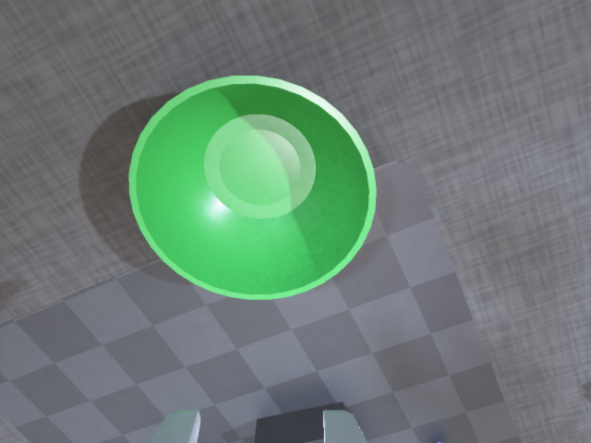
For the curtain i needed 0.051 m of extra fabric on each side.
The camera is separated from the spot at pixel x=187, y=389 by 0.32 m.
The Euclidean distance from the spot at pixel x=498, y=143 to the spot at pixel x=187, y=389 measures 0.24 m.
